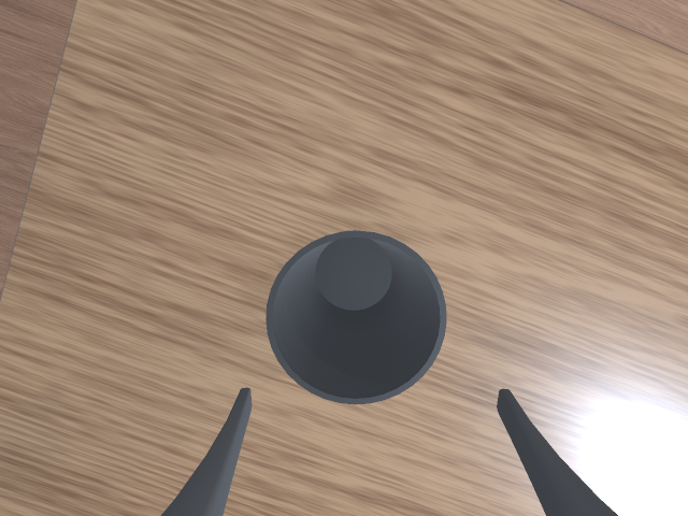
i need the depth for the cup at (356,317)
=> about 30.4 cm
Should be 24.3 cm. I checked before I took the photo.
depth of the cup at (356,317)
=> 24.3 cm
